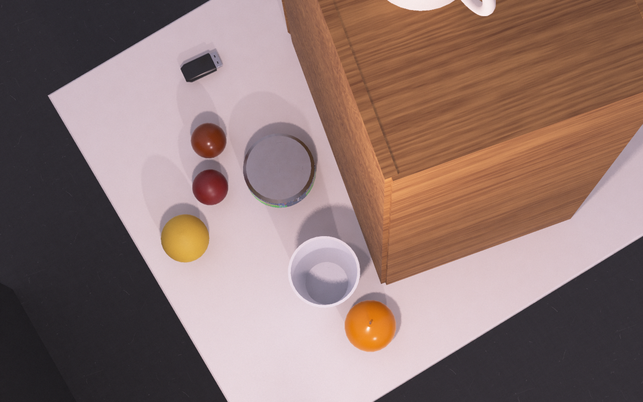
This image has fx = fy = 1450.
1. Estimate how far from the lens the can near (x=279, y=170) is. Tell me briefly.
The depth of the can near (x=279, y=170) is 171.3 centimetres.
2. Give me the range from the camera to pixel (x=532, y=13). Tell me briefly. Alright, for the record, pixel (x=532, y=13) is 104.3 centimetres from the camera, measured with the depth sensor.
Pixel (x=532, y=13) has a depth from the camera of 104.3 centimetres.
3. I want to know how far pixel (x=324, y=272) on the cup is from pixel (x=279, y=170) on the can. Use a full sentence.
The straight-line distance between pixel (x=324, y=272) on the cup and pixel (x=279, y=170) on the can is 12.1 centimetres.
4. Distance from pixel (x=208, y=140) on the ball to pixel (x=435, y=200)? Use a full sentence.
As the crow flies, pixel (x=208, y=140) on the ball to pixel (x=435, y=200) is 47 centimetres.
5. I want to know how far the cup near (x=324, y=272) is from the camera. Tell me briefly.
The depth of the cup near (x=324, y=272) is 157.9 centimetres.
